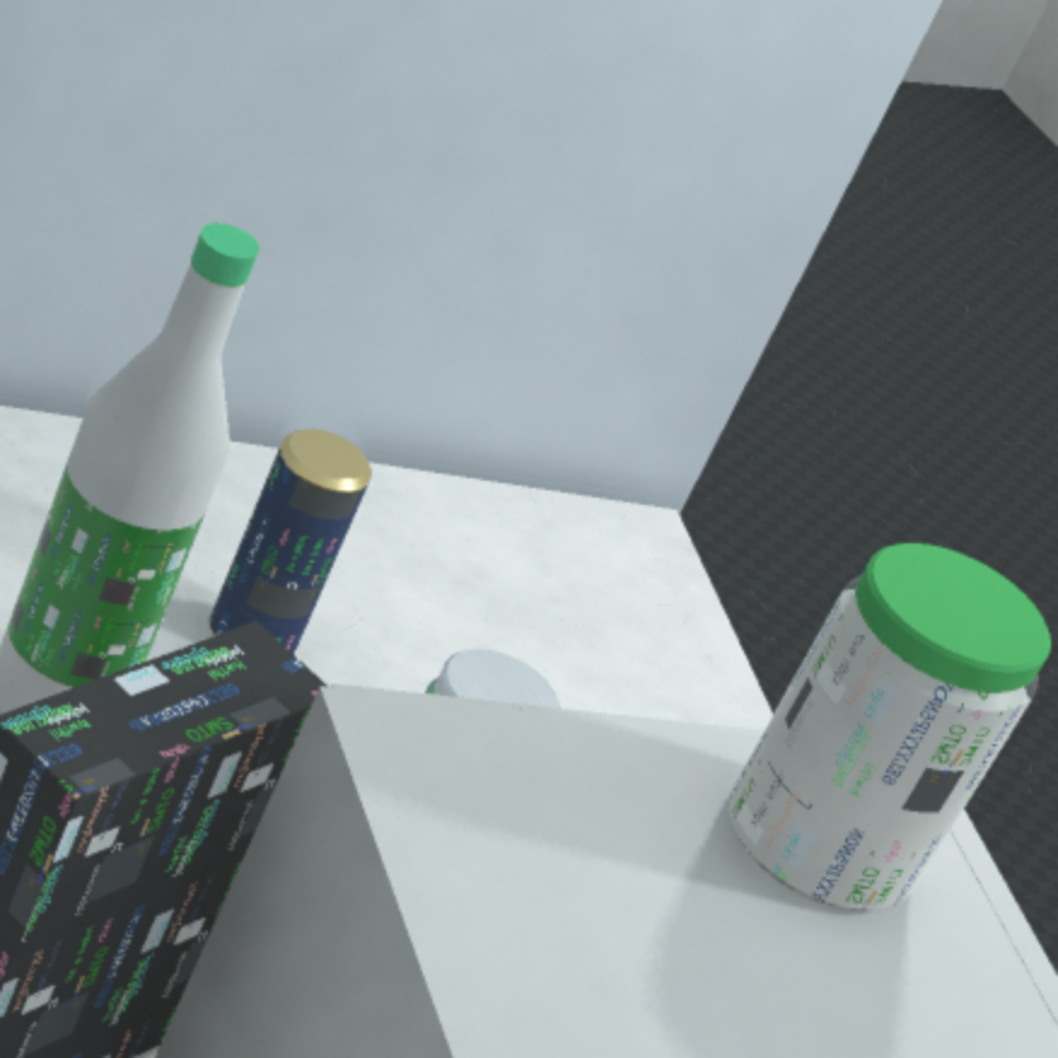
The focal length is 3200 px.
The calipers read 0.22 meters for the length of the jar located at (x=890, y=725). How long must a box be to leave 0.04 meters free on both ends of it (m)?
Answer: 0.3 meters
